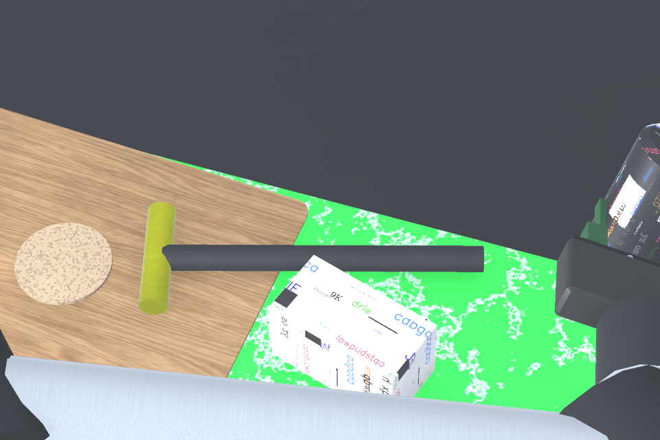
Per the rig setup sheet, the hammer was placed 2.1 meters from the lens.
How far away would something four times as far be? That would be 8.4 meters.
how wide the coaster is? 0.12 meters
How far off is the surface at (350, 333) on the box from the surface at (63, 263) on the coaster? I get 0.4 meters.
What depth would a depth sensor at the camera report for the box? Depth: 1.95 meters.
